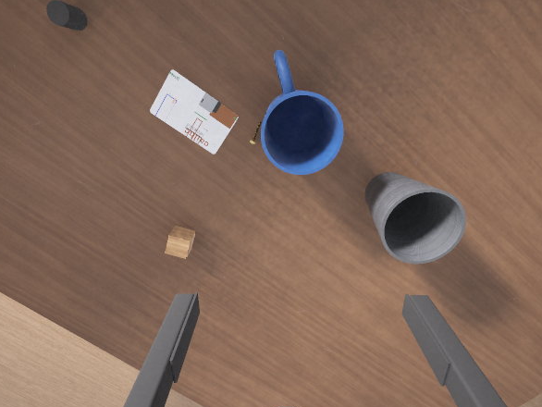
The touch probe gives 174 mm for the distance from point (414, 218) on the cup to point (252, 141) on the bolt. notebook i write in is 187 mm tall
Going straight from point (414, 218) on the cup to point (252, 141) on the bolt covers 174 mm.
